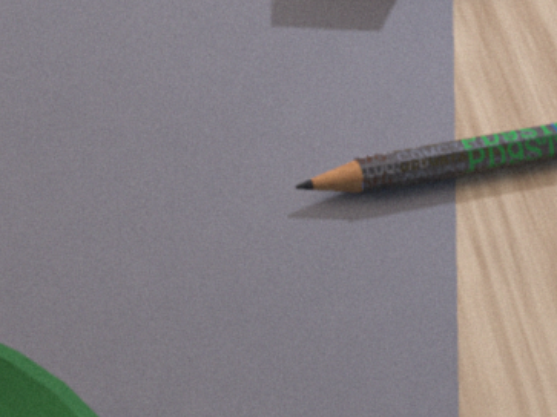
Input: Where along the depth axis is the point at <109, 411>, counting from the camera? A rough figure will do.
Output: Around 14 inches.
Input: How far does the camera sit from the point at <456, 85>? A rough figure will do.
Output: That's 18 inches.
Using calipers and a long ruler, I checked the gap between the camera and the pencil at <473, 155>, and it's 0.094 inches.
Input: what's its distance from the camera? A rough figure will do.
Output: That 0.094 inches doesn't fit this picture. I'd estimate 17 inches.
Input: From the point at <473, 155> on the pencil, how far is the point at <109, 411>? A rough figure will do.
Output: I'd say 5 inches.
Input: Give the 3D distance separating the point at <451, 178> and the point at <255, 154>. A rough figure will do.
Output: roughly 2 inches
